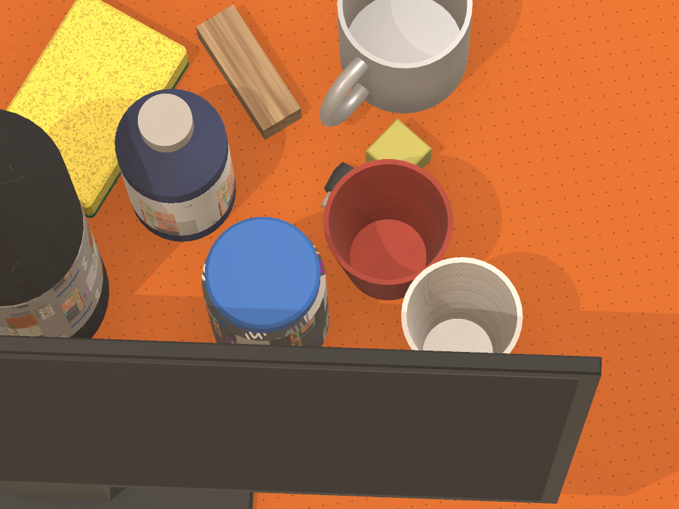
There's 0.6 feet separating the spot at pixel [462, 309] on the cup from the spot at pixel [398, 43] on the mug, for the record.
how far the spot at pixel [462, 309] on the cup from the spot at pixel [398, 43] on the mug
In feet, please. 0.6 feet
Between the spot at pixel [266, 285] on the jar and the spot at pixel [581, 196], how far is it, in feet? 0.8 feet
